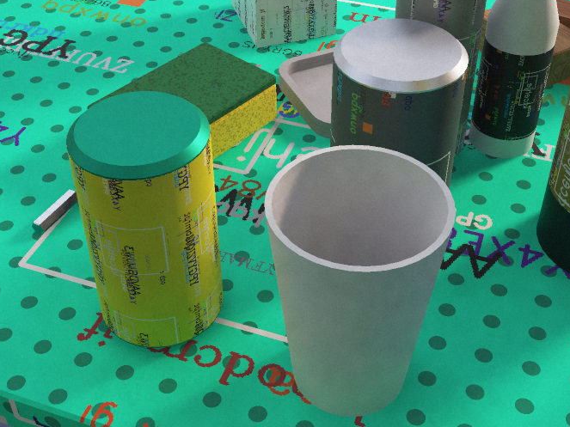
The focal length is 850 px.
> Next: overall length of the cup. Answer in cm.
12.7
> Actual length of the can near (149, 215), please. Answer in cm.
13.2
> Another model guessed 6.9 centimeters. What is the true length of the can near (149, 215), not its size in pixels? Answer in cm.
13.2
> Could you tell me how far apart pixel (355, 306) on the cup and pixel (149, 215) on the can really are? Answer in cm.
10.3
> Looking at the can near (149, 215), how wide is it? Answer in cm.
6.3
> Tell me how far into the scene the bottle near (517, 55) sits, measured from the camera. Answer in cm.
51.9
